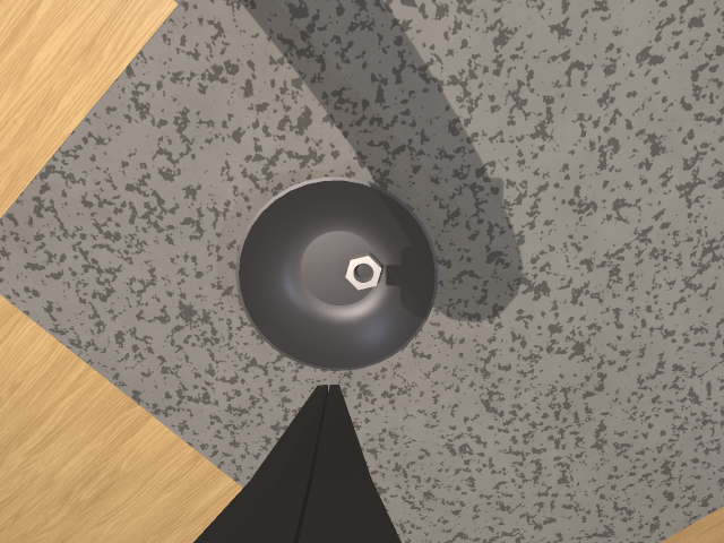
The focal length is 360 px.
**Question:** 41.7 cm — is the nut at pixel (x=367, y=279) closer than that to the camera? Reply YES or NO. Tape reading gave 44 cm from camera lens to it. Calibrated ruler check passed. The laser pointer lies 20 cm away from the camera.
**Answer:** NO

